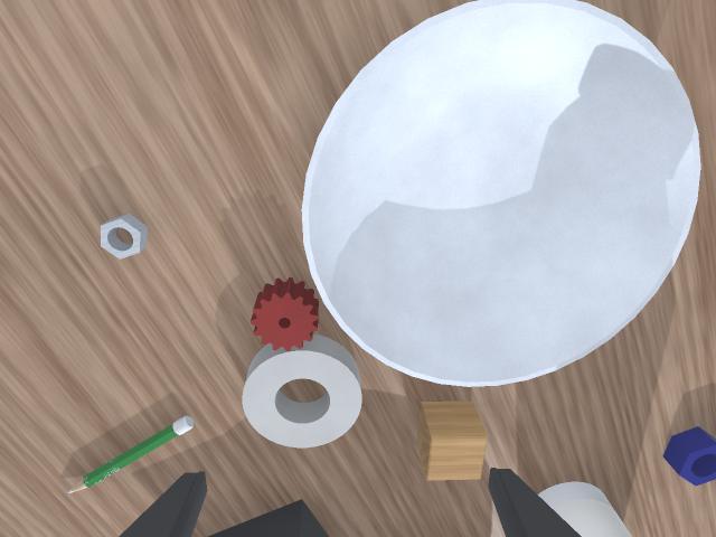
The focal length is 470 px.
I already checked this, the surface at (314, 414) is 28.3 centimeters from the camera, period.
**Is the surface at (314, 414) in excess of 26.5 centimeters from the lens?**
Yep

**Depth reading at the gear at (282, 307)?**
24.6 centimeters

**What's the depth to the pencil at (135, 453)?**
29.2 centimeters

